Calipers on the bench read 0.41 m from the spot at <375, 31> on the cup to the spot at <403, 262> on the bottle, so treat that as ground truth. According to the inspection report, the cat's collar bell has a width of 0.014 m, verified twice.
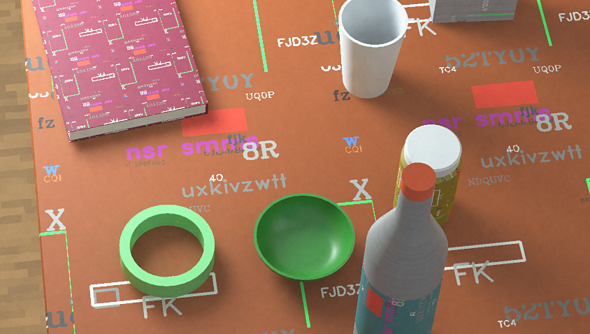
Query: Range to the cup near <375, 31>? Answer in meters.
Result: approximately 2.02 m
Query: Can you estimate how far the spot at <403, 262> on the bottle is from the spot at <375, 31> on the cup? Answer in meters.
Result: 0.41 m
